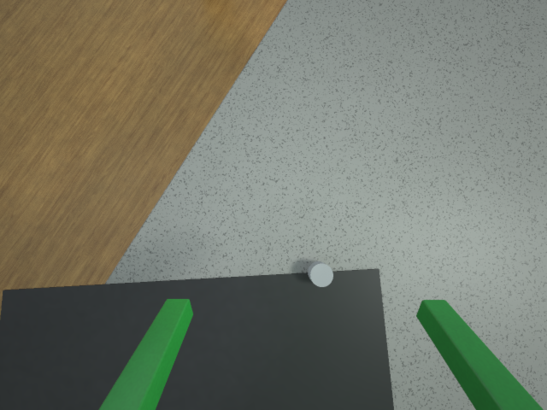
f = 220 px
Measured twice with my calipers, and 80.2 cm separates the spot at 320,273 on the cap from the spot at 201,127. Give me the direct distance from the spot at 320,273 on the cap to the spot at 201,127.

80.2 cm

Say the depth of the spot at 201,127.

81.8 cm

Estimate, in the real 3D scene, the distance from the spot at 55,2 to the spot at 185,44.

55.5 cm

